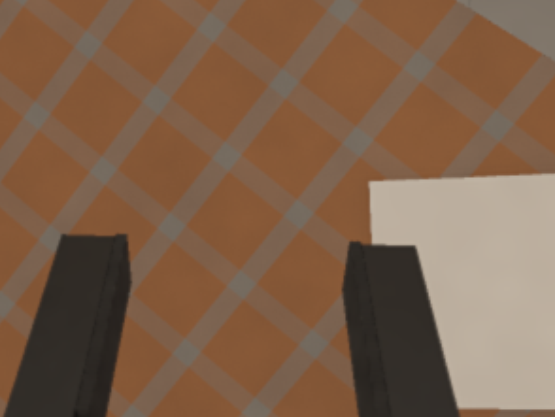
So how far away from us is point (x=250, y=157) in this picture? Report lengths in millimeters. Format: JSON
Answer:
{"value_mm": 324}
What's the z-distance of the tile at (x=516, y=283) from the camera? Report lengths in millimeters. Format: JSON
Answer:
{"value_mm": 317}
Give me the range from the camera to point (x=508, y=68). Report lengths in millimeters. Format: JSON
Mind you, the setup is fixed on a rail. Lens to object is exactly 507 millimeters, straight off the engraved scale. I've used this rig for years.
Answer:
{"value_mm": 507}
